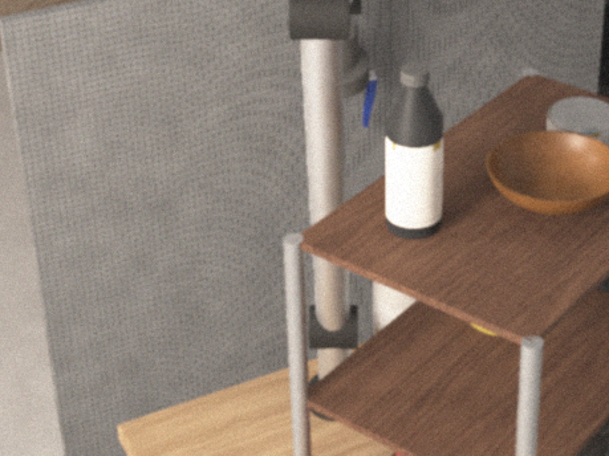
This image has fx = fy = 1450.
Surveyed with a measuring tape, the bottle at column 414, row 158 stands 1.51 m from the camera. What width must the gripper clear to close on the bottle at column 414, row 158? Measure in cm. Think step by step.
Distance = 151.0 cm (as stated)
Opposite edges: (386, 151), (442, 151)
Size in the image = 442 − 386 = 56 px
Actual size = distance × size in the image ÷ focal length = 151.0 × 56 ÷ 1450 = 5.8 cm
